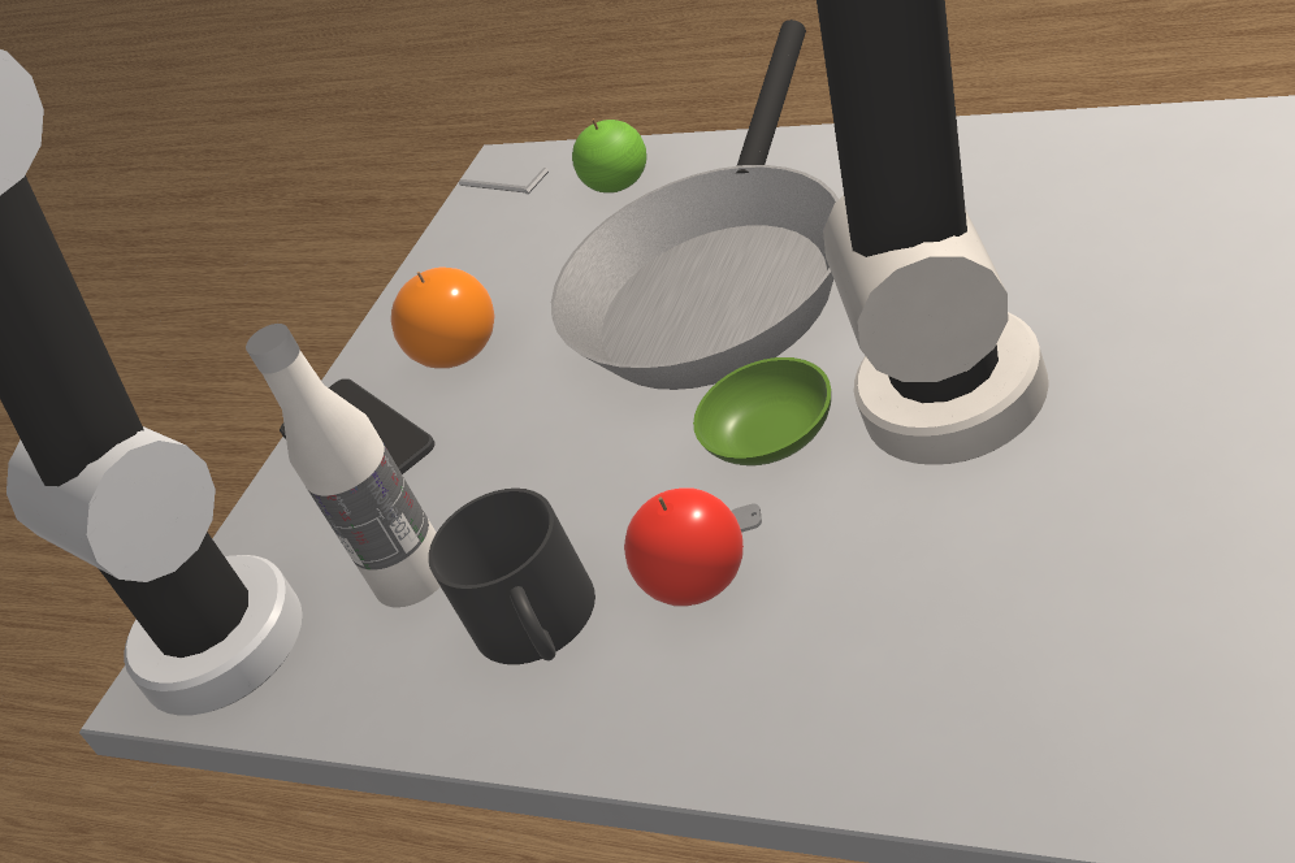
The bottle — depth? 1.3 metres
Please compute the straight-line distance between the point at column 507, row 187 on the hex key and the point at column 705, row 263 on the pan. 0.27 metres
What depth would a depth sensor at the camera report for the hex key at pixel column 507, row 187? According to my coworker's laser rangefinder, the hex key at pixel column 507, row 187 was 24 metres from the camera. It looks closer to 1.76 metres, so I'd double-check that 24 metres.
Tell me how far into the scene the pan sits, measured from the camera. 1.57 metres
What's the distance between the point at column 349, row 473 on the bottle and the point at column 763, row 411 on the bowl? 0.3 metres
